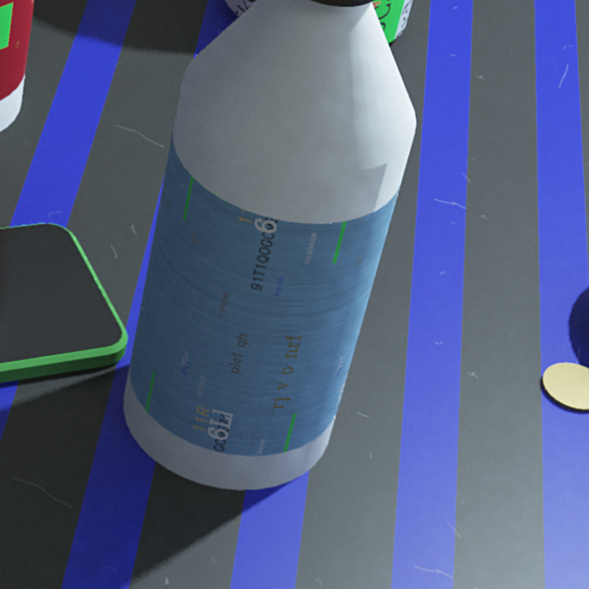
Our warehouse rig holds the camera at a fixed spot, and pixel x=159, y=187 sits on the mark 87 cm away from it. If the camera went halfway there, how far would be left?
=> It works out to 43.5 cm.
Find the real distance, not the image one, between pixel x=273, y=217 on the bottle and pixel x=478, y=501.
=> I get 16.7 cm.
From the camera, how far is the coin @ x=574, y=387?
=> That's 81.4 cm.
